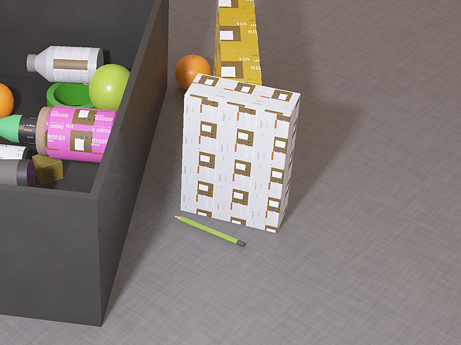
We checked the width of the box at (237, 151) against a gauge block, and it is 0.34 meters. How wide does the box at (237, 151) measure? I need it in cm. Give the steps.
True size = 34.0 cm (from the question)
There's nothing to calculate: the width is 34.0 cm.
